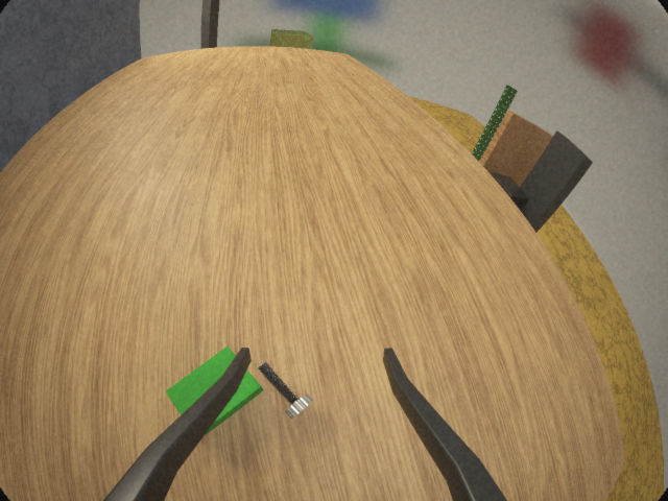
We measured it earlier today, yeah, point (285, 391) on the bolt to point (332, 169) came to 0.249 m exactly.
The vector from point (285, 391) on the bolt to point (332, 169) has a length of 0.249 m.
